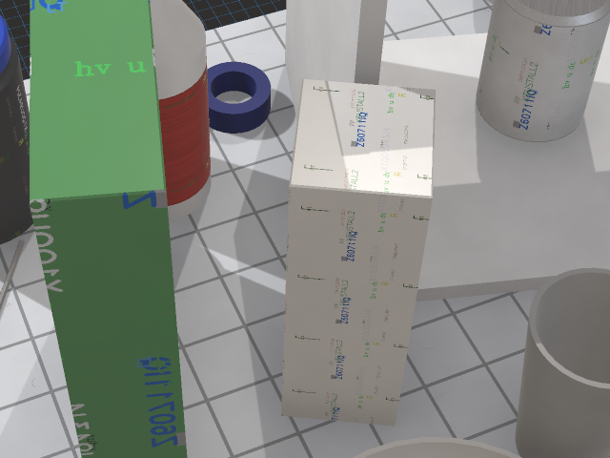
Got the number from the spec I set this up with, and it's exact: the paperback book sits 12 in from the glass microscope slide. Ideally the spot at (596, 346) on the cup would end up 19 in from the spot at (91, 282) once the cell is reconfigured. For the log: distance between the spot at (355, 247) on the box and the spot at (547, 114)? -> 11 in
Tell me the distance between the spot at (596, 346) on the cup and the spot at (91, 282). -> 12 in
